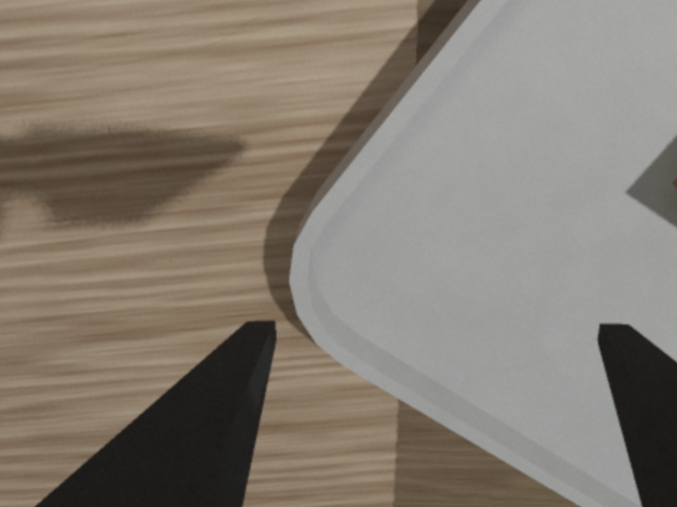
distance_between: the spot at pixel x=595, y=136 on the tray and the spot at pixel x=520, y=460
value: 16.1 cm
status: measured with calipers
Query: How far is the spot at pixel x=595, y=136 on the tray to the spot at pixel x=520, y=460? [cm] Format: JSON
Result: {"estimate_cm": 16.1}
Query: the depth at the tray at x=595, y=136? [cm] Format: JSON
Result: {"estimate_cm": 28}
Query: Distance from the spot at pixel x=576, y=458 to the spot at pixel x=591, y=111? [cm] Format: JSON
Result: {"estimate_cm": 18.6}
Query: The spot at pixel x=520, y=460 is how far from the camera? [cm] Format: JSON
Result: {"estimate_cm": 34.7}
